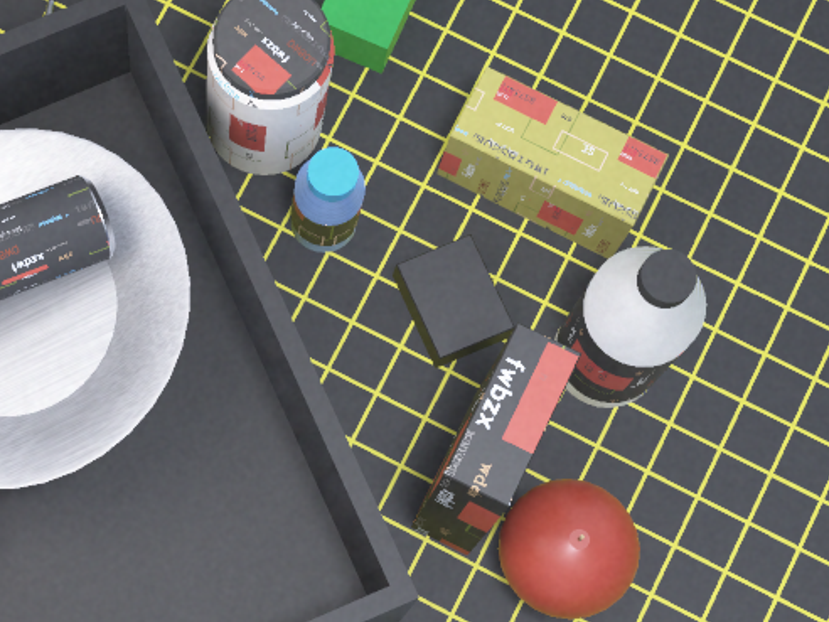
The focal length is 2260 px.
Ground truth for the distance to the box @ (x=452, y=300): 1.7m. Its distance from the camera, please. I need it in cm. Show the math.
Distance ≈ 170.0 cm (given)
So the depth is 170.0 cm.
